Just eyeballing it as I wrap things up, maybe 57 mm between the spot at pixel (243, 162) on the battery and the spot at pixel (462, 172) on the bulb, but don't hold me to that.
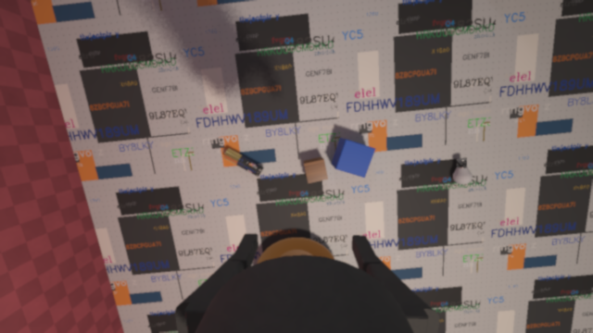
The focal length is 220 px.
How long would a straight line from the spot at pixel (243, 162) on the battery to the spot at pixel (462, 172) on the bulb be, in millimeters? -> 355
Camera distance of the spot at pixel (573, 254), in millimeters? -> 413
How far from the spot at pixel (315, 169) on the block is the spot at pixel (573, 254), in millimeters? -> 508
